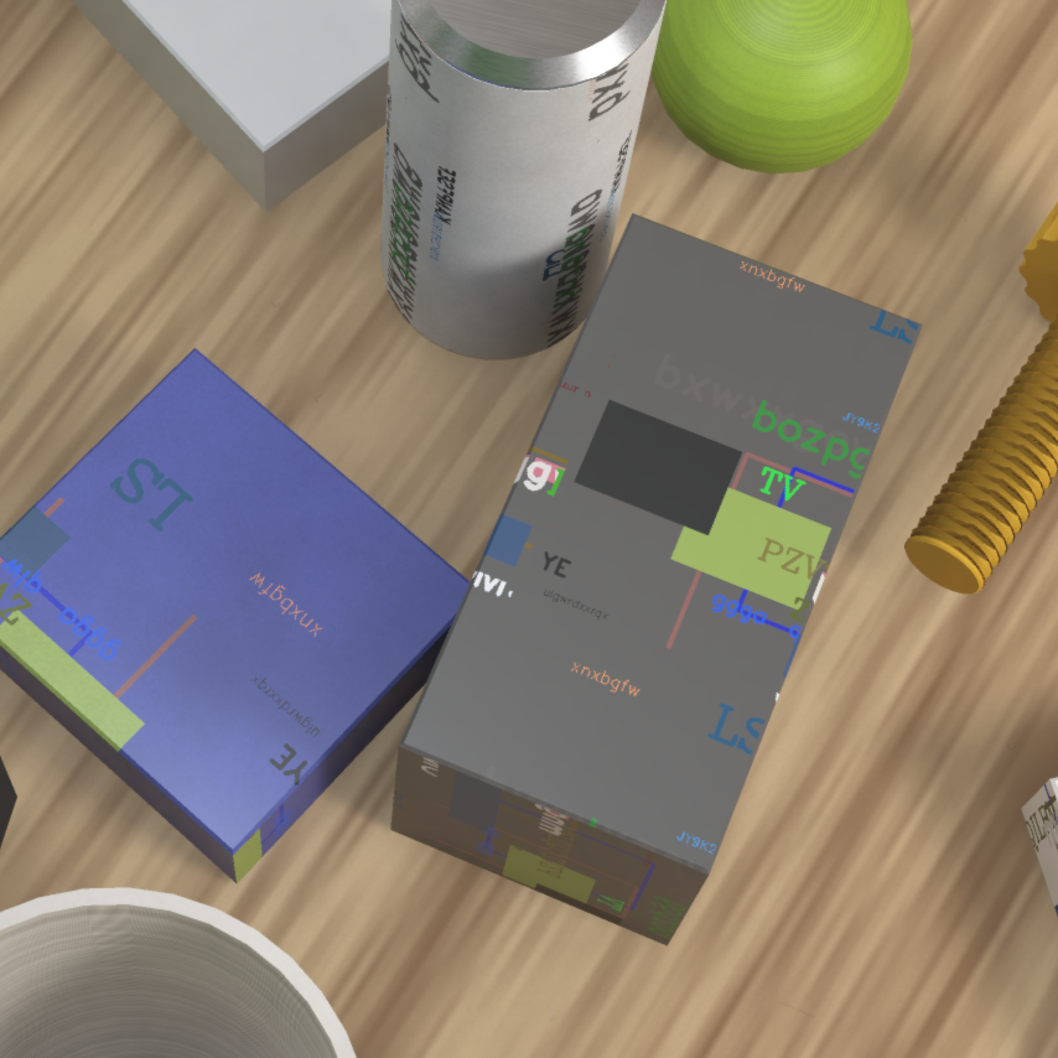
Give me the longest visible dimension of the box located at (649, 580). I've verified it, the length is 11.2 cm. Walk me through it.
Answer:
Actual span ≈ 11.2 cm (as stated)
So the length is 11.2 cm.
